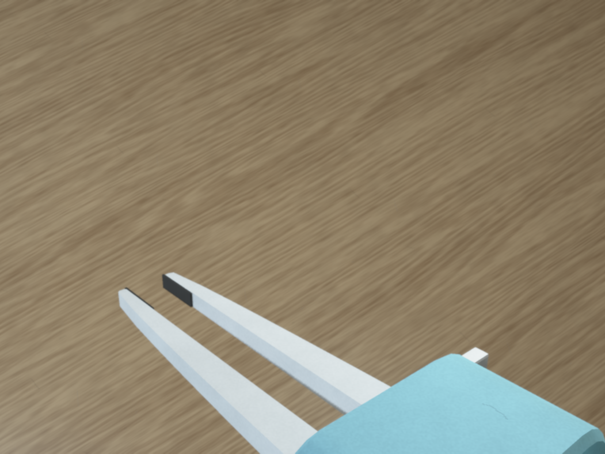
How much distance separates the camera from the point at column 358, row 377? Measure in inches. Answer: 9 in
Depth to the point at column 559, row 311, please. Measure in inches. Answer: 53.3 in
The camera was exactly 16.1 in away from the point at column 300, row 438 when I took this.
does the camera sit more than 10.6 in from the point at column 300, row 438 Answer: yes
